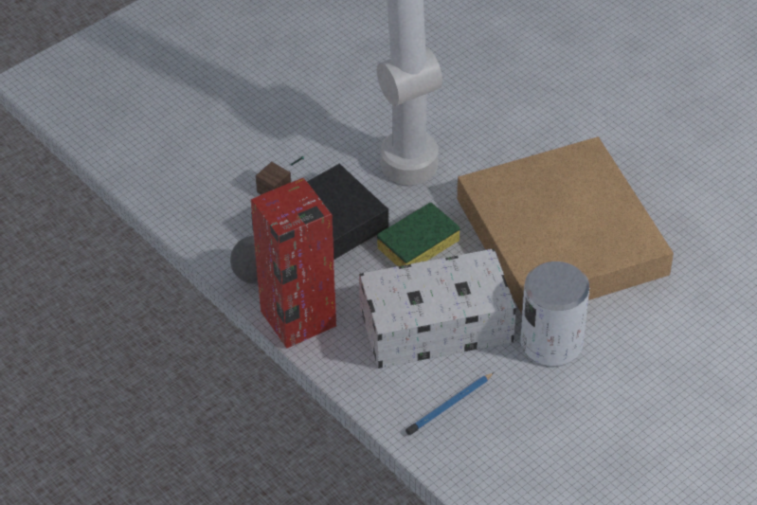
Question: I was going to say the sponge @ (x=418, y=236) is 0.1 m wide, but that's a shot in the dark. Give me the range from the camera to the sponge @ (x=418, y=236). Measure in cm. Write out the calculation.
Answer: Actual span ≈ 6.1 cm
Endpoints: (406, 217), (431, 258)
Span in pixels = sqrt((431 - 406)^2 + (258 - 217)^2) = 48 px
Focal length ≈ 1920 px
Depth = focal length * actual span / span in pixels = 1920 * 6.1 / 48 = 244.0 cm
